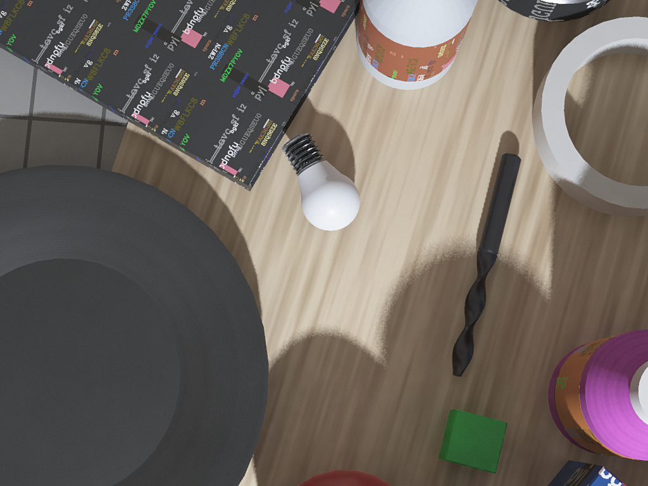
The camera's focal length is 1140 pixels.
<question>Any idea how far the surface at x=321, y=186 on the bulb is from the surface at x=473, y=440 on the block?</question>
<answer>0.142m</answer>
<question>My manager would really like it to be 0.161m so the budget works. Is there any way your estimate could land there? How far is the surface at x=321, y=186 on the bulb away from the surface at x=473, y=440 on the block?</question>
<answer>0.142m</answer>
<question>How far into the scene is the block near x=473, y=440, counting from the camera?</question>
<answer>0.54m</answer>
